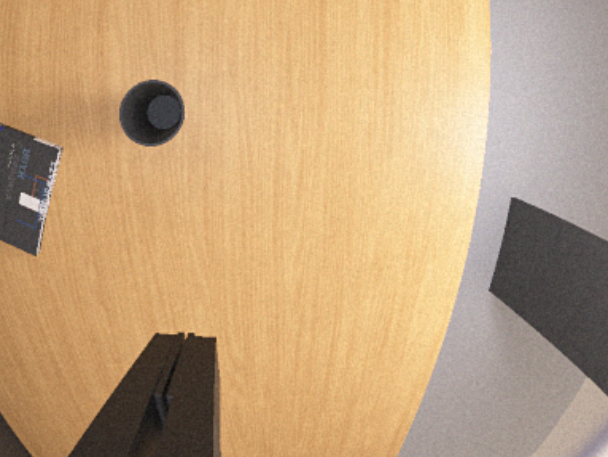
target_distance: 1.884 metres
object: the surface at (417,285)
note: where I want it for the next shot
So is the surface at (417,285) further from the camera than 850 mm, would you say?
No.
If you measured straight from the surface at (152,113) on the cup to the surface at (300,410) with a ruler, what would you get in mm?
595 mm.
